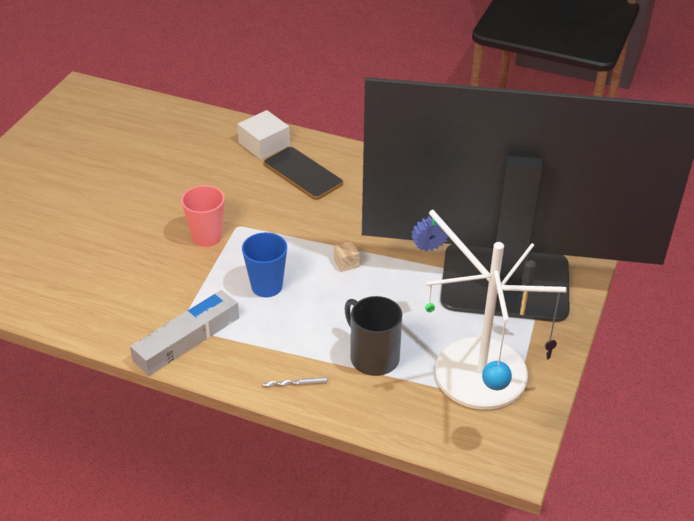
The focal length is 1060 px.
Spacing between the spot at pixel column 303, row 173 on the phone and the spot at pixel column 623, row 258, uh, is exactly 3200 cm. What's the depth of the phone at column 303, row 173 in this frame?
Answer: The phone at column 303, row 173 sits about 207 cm away.
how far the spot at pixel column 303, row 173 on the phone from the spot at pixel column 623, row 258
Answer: Roughly 64 cm. The 3200 cm figure must have the wrong number or unit.
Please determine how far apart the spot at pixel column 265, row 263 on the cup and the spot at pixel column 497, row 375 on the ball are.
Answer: Somewhere around 46 cm.
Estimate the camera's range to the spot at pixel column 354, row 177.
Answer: The spot at pixel column 354, row 177 sits about 208 cm away.
